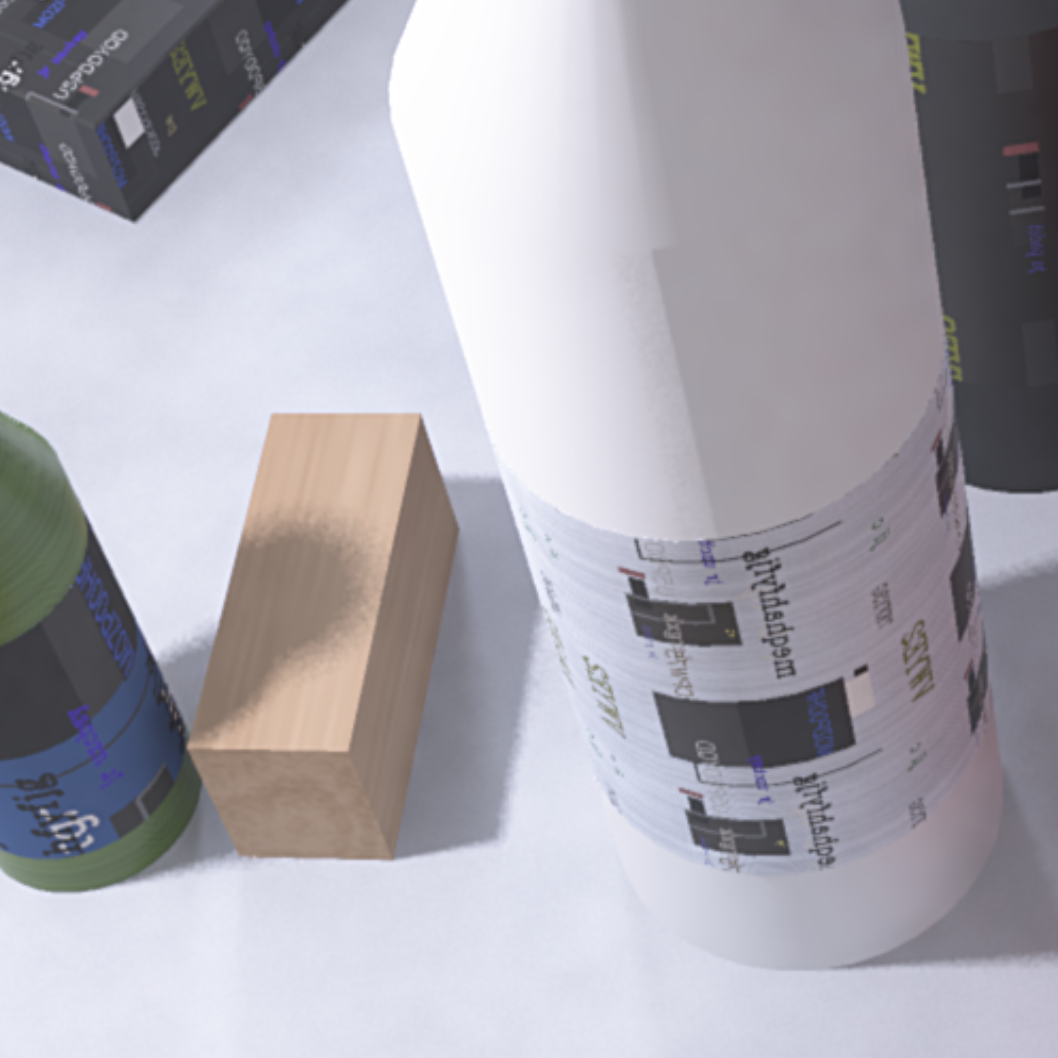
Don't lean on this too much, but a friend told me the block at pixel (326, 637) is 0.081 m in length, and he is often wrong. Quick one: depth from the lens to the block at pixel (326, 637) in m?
Around 0.726 m.

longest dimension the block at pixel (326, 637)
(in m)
Around 0.104 m.

